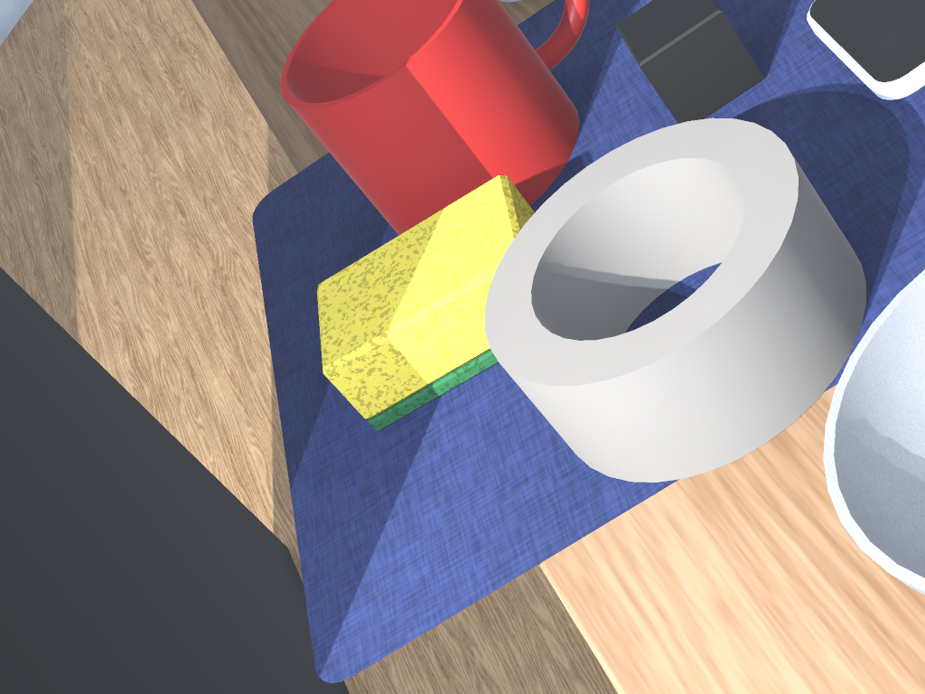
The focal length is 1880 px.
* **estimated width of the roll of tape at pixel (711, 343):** 10.7 cm
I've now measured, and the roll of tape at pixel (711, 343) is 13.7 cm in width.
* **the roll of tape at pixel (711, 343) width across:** 13.7 cm
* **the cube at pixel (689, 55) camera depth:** 86.9 cm
